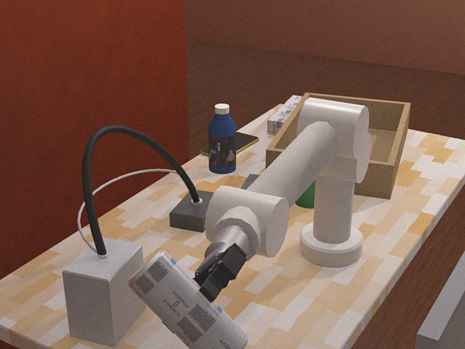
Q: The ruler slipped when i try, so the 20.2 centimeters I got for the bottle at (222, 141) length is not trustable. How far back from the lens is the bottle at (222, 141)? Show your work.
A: Physical span ~ 15.1 cm
Edges: (222, 103), (222, 173)
Span in the image = 173 - 103 = 70 px
Focal length ~ 710 px
Depth = focal length * physical span / span in the image = 710 * 15.1 / 70 = 153.2 cm
